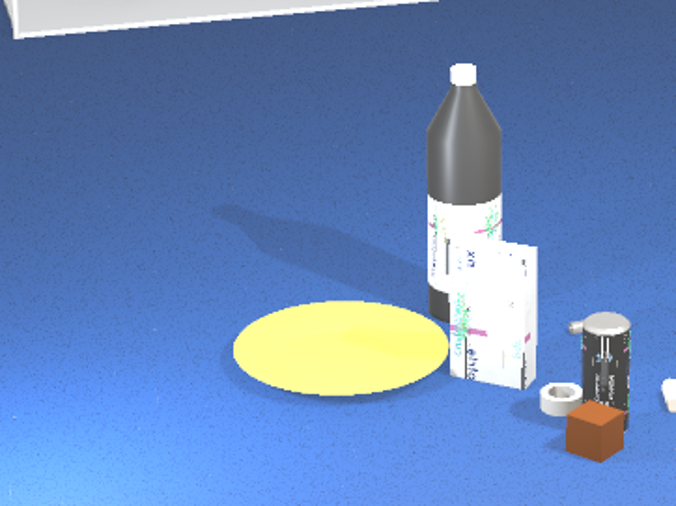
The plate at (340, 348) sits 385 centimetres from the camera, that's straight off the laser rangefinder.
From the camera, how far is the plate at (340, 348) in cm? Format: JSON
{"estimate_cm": 385}
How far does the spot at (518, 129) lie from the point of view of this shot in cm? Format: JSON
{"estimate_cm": 447}
